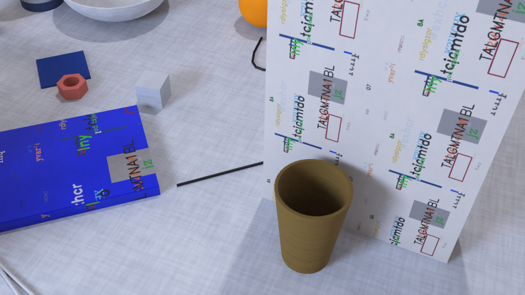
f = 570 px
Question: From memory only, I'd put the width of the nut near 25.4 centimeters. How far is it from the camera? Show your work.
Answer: True size ≈ 3.6 cm
Edge pixels: (58, 88), (87, 85)
Size in pixels = √((87 - 58)² + (88 - 85)²) = 29 px
Depth = focal length × true size / size in pixels = 570 × 3.6 / 29 = 70.8 cm
